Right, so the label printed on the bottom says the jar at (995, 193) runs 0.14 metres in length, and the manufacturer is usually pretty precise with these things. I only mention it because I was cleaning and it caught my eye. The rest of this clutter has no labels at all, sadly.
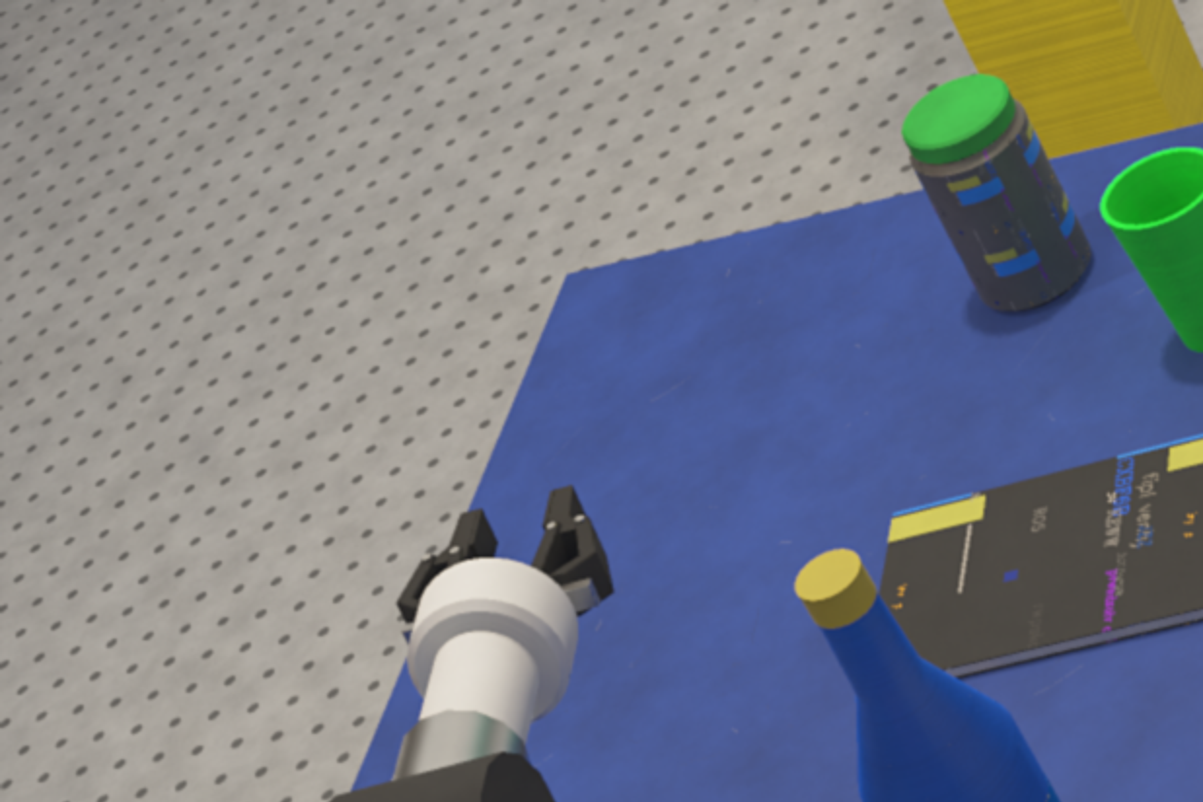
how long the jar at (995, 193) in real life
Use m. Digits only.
0.14
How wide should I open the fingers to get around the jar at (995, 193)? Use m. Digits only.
0.07
